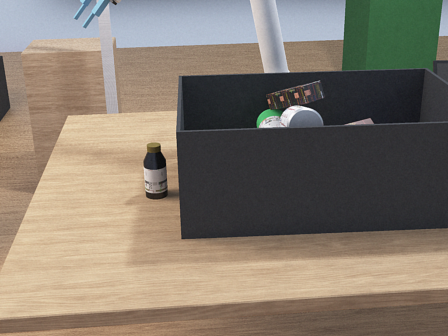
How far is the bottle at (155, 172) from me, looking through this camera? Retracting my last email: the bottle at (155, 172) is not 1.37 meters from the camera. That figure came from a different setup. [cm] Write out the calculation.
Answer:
Real size ≈ 4.9 cm
Edges: (143, 171), (166, 170)
Size in pixels = √((166 − 143)² + (171 − 170)²) = 23 px
Focal length ≈ 640 px
Depth = focal length × real size / size in pixels = 640 × 4.9 / 23 = 136.3 cm
